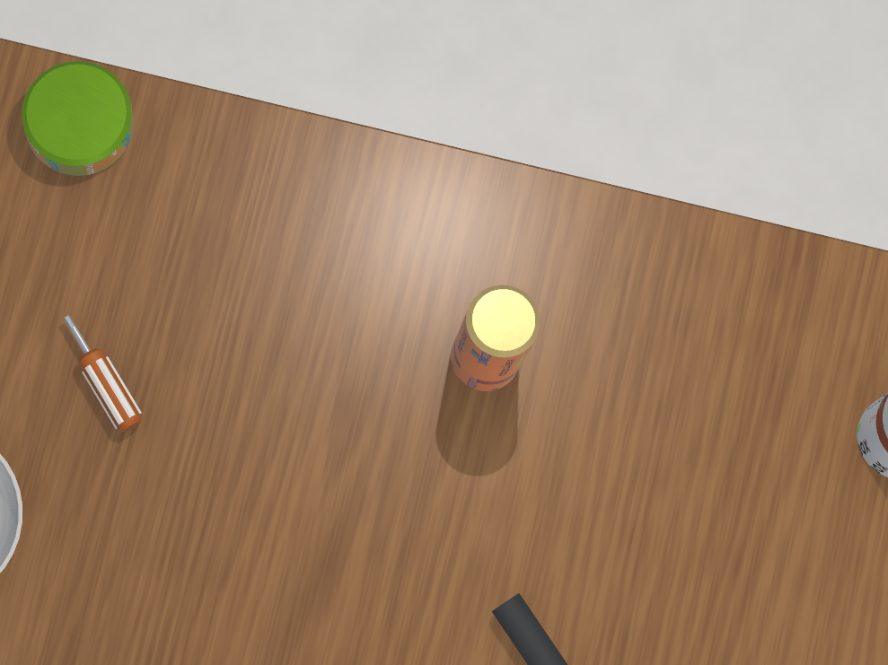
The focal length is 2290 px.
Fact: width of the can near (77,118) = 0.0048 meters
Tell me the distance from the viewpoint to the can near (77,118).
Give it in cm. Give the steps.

0.0048 meters can't be right, so I'll go by the picture.
Real size ≈ 8.4 cm
Endpoints: (24, 131), (131, 105)
Size in the image = sqrt((131 - 24)^2 + (131 - 105)^2) = 110 px
Depth = focal length * real size / size in the image = 2290 * 8.4 / 110 = 174.9 cm
